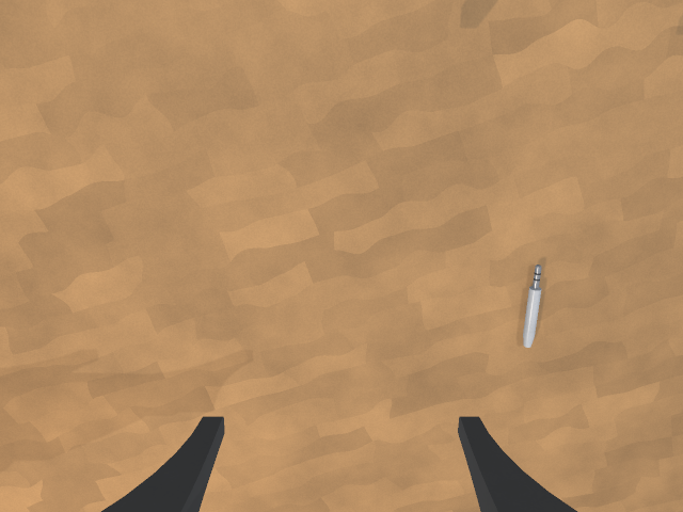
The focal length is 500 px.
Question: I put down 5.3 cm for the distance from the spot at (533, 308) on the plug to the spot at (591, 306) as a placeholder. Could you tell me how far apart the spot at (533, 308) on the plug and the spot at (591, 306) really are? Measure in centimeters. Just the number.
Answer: 3.8

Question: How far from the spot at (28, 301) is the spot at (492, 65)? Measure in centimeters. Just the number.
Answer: 27.5

